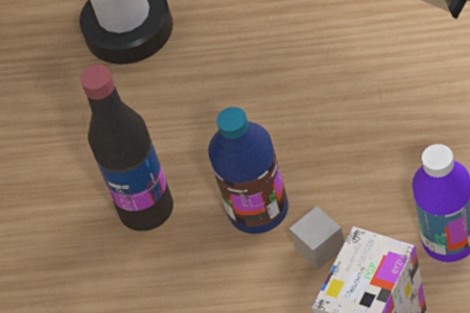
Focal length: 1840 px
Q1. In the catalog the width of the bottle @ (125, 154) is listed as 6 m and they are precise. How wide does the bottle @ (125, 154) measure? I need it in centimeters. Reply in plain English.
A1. I think there's been a mix-up: it looks like 6 centimeters, not 6 m.

